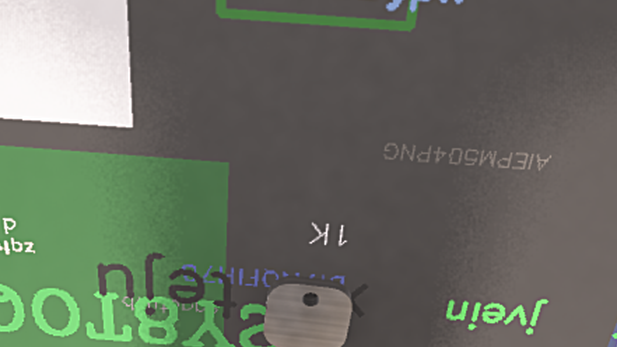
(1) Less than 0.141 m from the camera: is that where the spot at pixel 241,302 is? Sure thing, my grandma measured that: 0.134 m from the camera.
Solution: yes
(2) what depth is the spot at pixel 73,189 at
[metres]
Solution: 0.121 m
